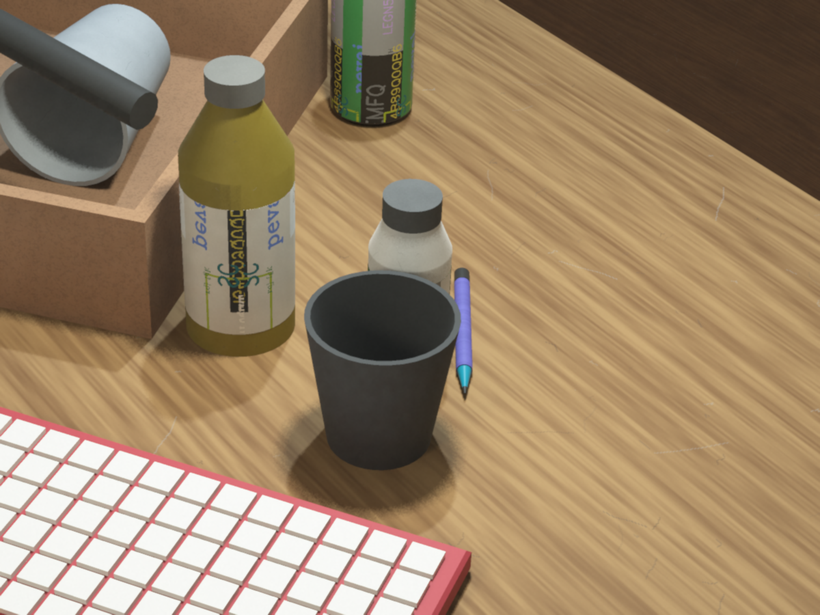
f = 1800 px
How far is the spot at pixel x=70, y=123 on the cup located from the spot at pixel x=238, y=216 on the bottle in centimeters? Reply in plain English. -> roughly 24.8 cm
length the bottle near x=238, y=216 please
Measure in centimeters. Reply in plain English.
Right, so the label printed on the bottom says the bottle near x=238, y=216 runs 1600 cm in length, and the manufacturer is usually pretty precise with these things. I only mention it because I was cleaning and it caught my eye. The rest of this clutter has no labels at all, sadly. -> 1600 cm can't be right. It looks like about 16.2 cm.
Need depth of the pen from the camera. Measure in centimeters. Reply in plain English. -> 96.6 cm.
